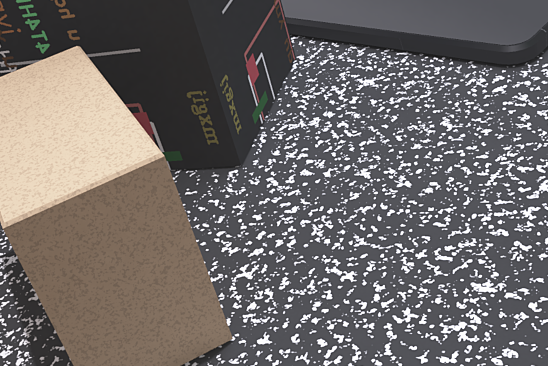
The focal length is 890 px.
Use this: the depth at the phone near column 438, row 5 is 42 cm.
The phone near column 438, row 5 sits 42 cm from the camera.
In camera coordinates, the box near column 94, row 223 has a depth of 24 cm.
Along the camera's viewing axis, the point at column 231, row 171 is 36 cm out.
